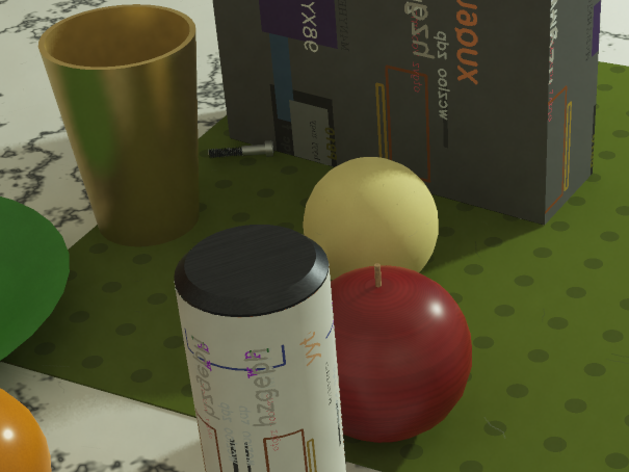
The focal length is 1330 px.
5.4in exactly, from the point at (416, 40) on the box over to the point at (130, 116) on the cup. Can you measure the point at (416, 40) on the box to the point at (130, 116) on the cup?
The straight-line distance between the point at (416, 40) on the box and the point at (130, 116) on the cup is 5.4in.

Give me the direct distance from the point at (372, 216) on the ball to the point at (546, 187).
The segment joining the point at (372, 216) on the ball and the point at (546, 187) has a length of 4.2in.

